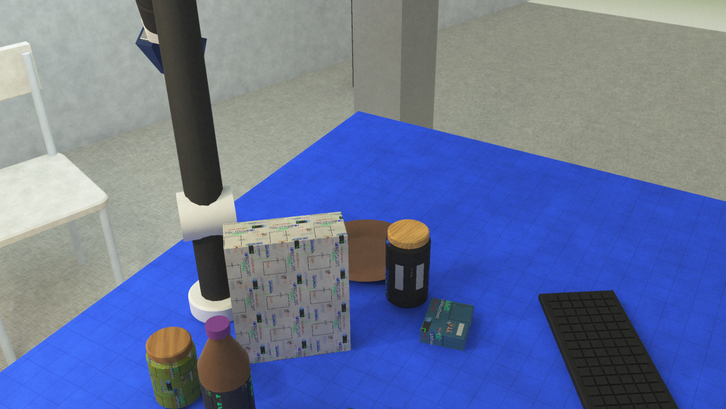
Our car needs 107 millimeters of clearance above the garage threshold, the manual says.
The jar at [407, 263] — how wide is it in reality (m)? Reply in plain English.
For the jar at [407, 263], the width is 0.072m.

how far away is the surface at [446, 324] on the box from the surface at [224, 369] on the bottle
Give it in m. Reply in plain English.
The direct distance between the surface at [224, 369] on the bottle and the surface at [446, 324] on the box works out to 0.403m.

